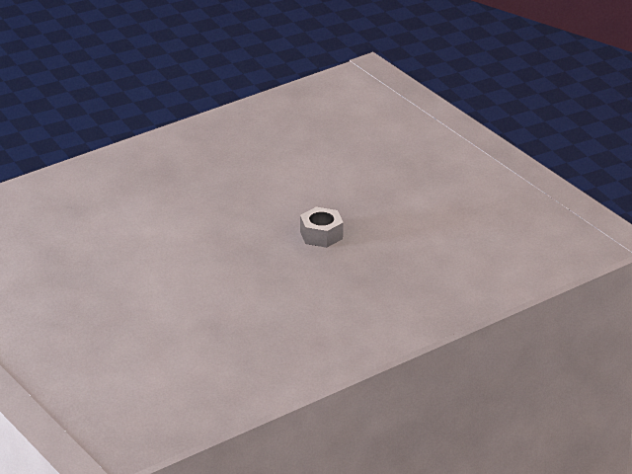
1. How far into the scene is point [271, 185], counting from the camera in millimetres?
1134 millimeters.
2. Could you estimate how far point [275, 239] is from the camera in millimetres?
1092 millimeters.
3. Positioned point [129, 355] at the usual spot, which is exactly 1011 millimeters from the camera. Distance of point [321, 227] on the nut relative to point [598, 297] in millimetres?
140 millimeters.
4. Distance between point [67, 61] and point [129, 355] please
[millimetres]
2854 millimeters.
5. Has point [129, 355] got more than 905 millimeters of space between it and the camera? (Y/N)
Y.
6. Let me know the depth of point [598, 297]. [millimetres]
1077 millimeters.
